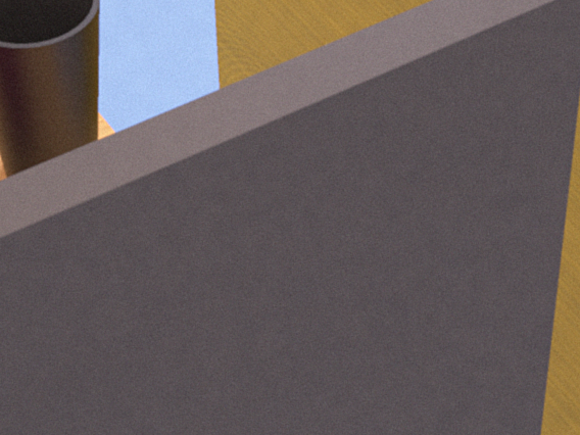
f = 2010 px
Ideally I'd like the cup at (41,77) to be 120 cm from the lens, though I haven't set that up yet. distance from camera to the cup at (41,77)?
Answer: Depth: 94.4 cm.
